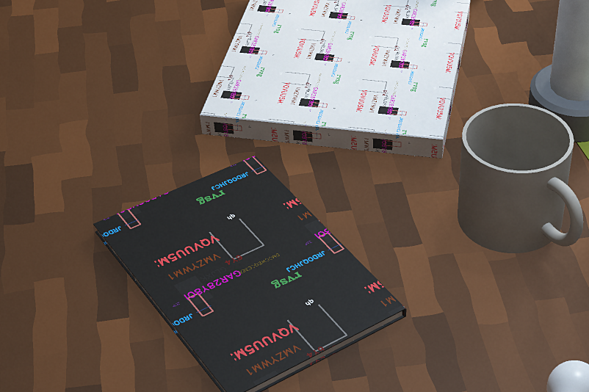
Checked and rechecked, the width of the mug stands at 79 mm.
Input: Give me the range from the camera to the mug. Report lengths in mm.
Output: 861 mm
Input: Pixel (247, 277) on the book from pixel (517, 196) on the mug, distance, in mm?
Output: 204 mm
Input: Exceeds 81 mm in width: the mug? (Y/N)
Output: N
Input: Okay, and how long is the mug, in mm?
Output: 113 mm
